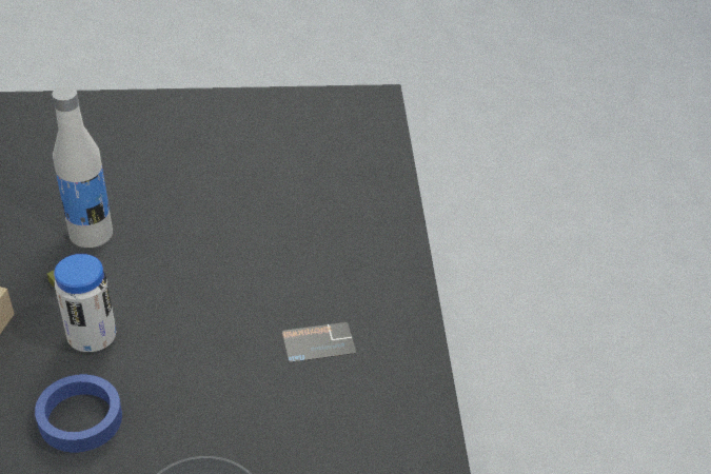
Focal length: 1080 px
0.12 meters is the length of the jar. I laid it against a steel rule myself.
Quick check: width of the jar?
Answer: about 0.06 meters
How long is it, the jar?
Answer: 0.12 meters
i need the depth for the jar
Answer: about 1.25 meters
